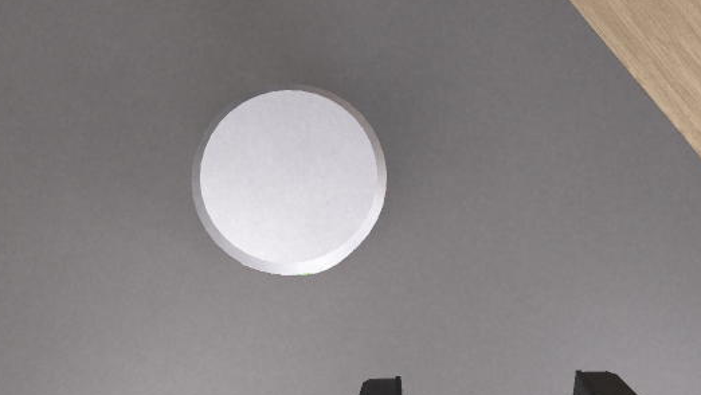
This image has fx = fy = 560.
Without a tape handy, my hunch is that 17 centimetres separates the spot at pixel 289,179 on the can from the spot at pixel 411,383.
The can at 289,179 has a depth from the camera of 21 centimetres.
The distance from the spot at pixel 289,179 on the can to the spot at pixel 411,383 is 15.7 centimetres.
